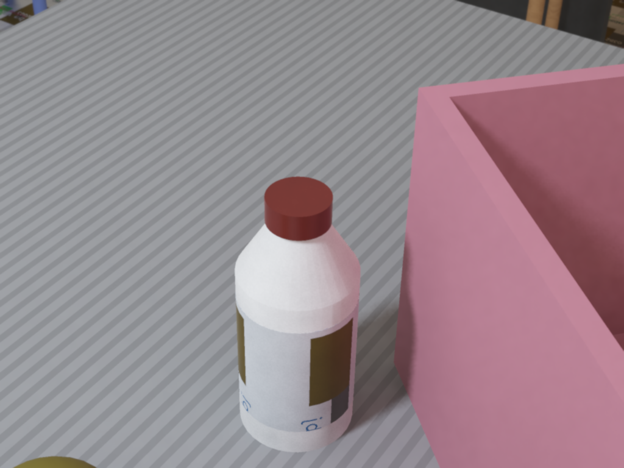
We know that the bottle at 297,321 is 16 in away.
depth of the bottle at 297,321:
16 in
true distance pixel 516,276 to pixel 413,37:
17.6 in
